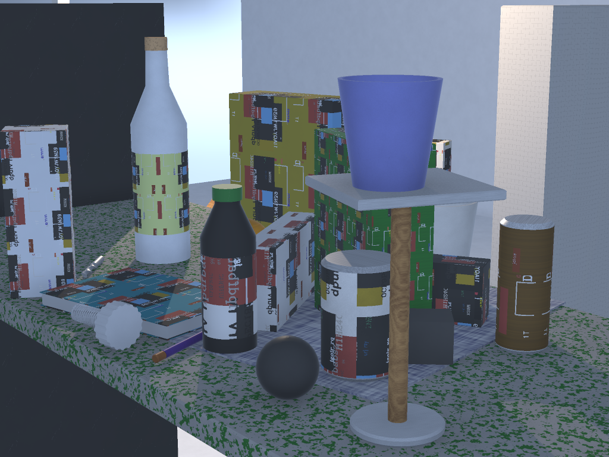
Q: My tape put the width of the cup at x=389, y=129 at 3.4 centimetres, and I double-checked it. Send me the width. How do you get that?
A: Physical size ≈ 3.4 cm (given)
There's nothing to calculate: the width is 3.4 cm.
